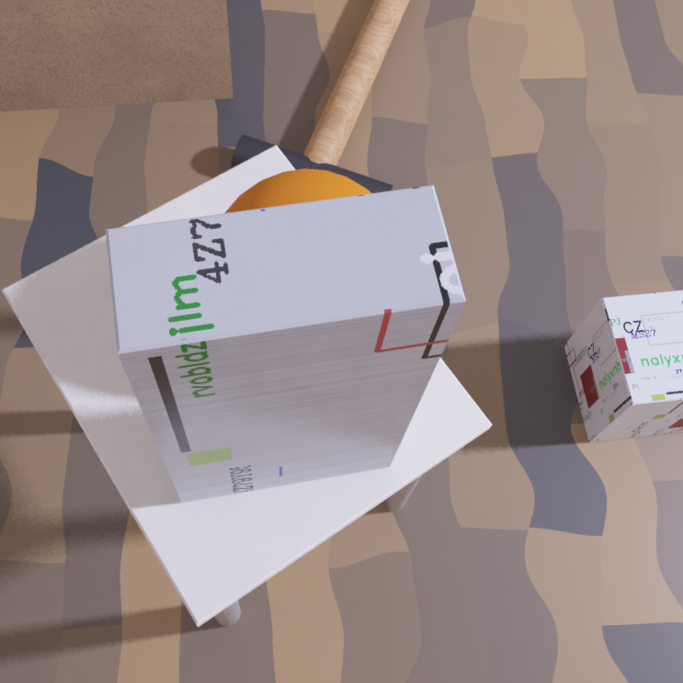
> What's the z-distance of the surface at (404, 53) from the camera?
67.8 cm
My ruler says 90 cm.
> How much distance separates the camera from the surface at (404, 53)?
90 cm
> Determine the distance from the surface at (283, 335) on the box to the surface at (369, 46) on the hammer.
63.5 cm
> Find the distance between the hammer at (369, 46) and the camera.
85.8 cm
